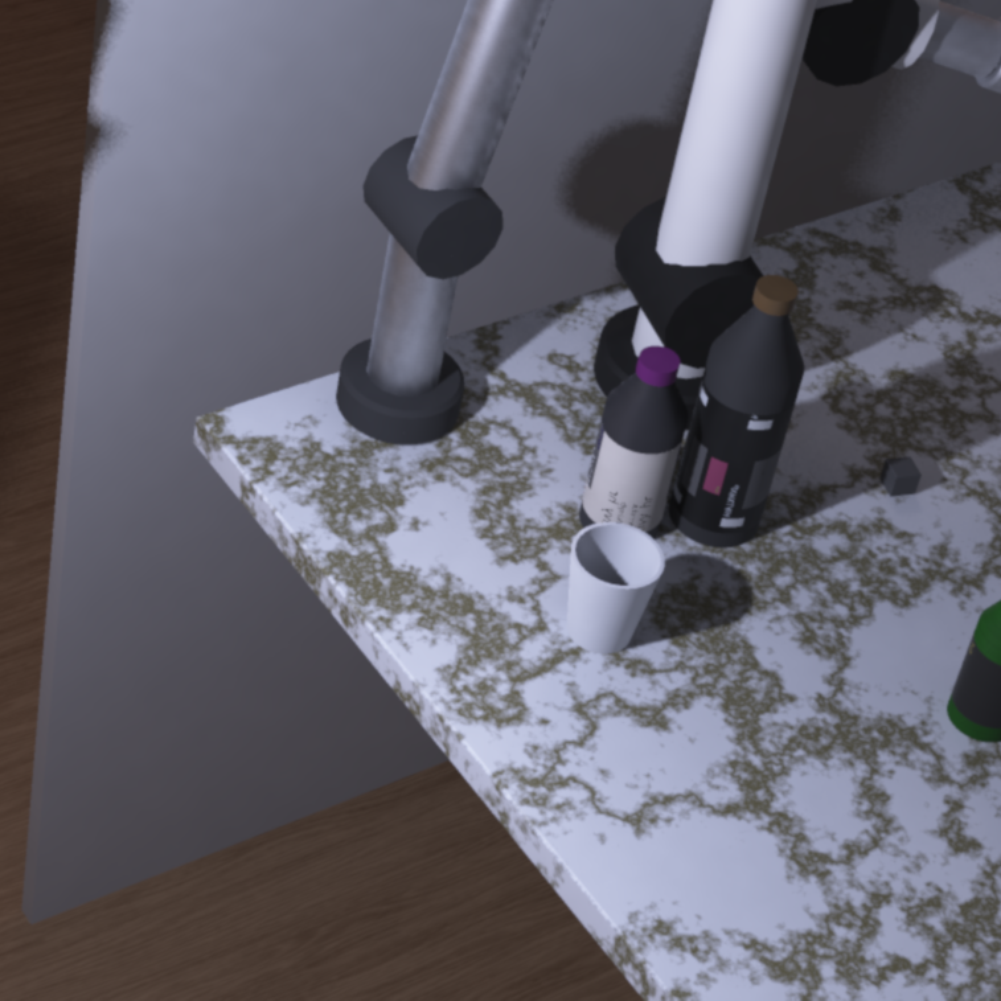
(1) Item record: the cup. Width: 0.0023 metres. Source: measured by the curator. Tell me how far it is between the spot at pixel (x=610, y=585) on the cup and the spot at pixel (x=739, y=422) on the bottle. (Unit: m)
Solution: 0.17 metres.
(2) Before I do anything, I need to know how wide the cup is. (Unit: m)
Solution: It looks closer to 0.06 metres, so I'd double-check that 0.0023 metres.
